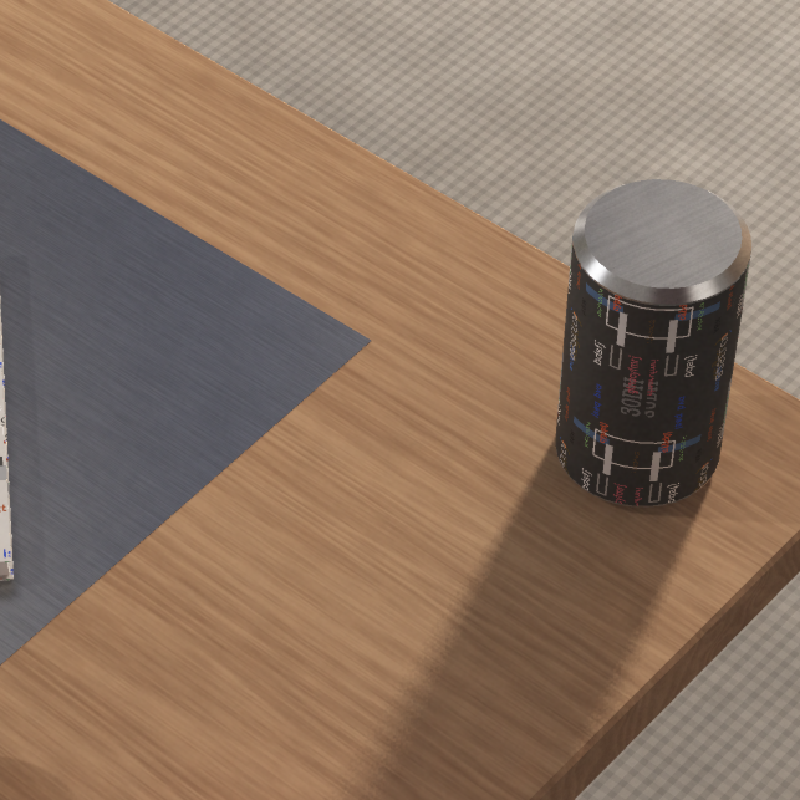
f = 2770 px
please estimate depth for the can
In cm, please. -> The can sits about 102.4 cm away.
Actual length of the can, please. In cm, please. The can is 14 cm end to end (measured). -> 14 cm, going by the figure you gave.
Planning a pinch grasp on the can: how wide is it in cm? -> 6.8 cm wide.
